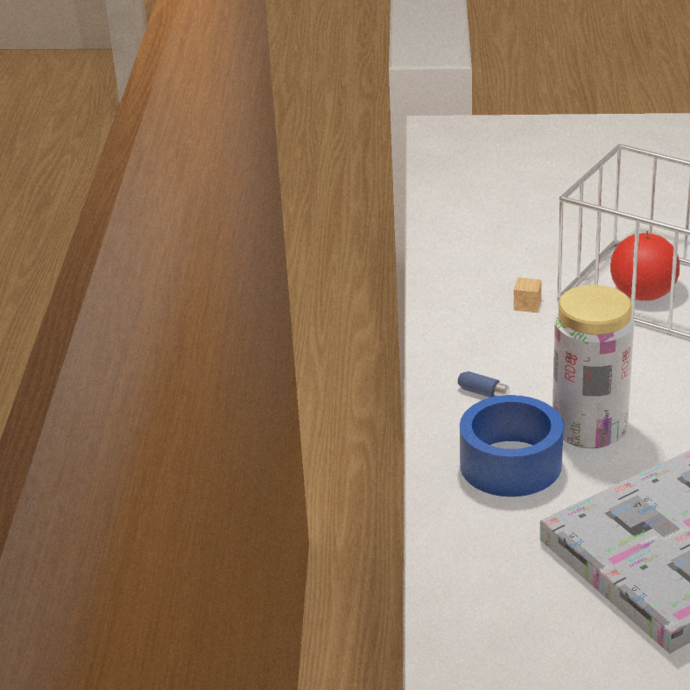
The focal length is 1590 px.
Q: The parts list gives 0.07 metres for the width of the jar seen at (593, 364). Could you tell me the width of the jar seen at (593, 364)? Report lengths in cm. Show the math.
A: True size: about 7.0 cm (given)
There's nothing to calculate: the width is 7.0 cm.
